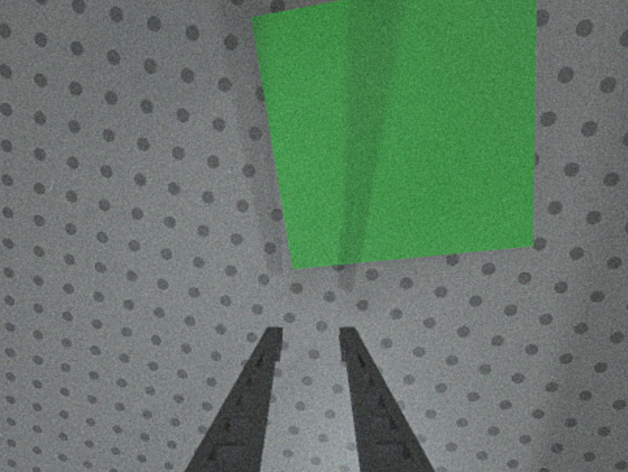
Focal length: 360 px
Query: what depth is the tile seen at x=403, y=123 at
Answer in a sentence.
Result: The tile seen at x=403, y=123 sits about 12.5 cm away.
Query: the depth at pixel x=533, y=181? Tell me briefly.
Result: Around 12.4 cm.
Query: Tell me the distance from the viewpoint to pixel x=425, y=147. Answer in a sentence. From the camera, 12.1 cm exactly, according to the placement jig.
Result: It's 12.1 cm away.
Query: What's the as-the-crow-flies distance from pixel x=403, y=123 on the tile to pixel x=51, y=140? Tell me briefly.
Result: 13 cm
